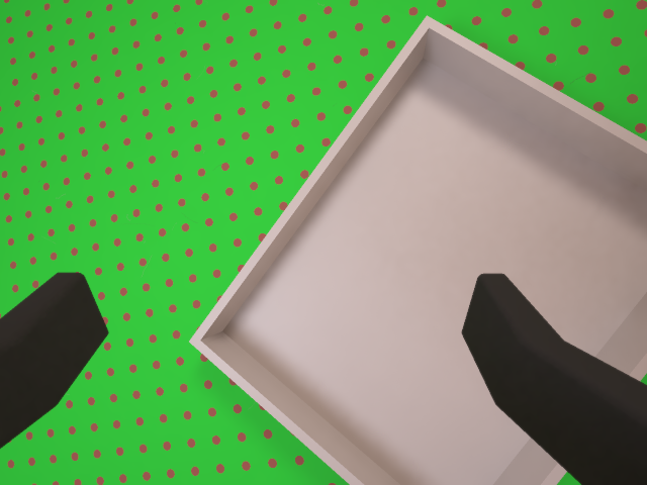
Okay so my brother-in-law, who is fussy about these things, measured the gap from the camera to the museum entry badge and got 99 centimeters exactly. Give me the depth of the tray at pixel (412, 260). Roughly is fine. 28 centimeters.
